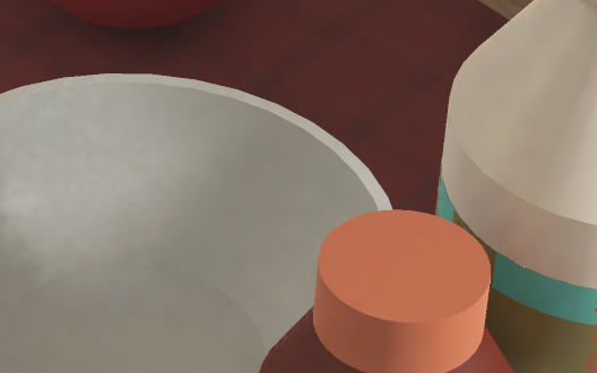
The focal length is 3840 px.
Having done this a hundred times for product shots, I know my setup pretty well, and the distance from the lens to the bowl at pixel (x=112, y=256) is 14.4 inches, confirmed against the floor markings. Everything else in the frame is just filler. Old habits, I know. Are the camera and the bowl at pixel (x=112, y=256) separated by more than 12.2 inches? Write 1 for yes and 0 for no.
1
